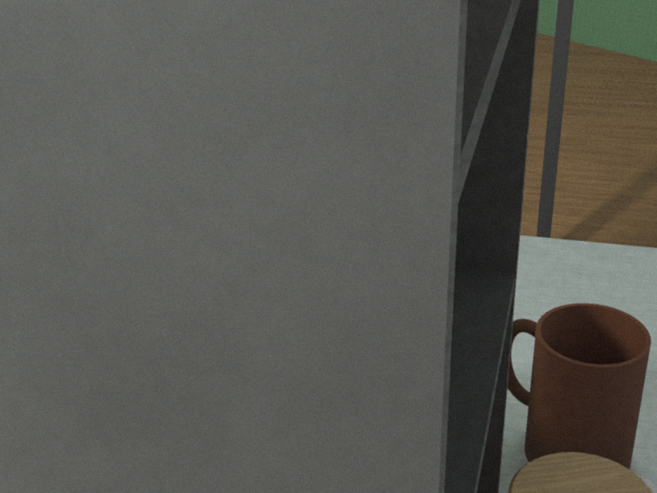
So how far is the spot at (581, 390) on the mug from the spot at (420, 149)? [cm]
~49.3 cm.
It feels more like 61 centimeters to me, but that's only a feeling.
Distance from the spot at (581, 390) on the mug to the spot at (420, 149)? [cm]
~49.3 cm.
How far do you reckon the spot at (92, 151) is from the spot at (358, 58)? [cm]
~7 cm.
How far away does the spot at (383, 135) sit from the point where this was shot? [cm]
~22.1 cm.
